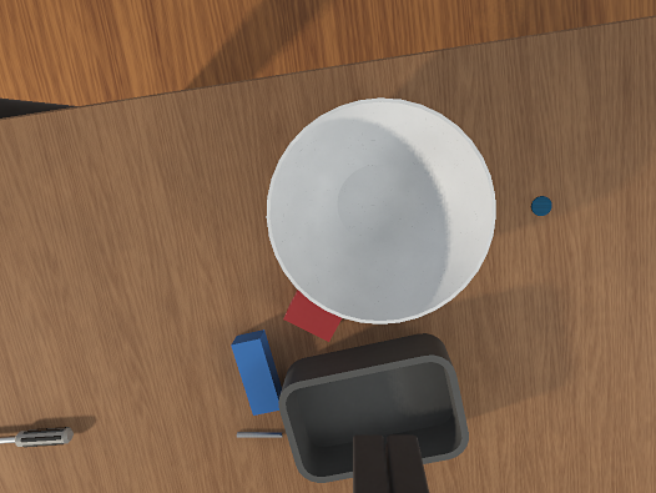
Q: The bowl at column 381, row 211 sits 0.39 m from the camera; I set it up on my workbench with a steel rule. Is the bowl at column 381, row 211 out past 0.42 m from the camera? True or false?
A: false
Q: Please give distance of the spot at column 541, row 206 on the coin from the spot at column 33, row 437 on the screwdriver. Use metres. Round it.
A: 0.52 m
